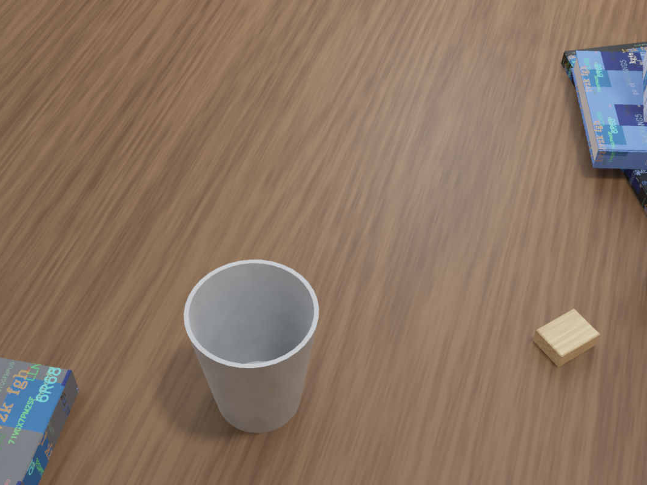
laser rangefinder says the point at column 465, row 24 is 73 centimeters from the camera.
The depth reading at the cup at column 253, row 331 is 50 centimeters.
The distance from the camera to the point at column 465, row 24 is 73 centimeters.
